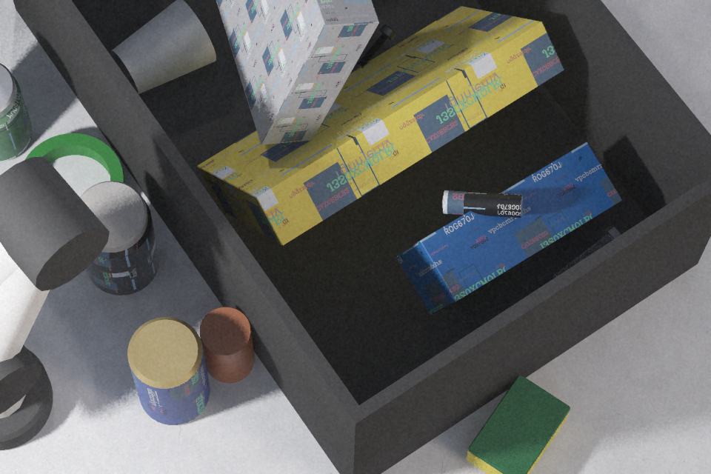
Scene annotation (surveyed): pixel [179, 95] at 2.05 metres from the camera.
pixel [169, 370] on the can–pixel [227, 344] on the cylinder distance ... 0.07 metres.
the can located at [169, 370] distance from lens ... 1.81 metres.
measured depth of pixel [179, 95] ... 2.05 metres.
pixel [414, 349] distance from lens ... 1.95 metres.
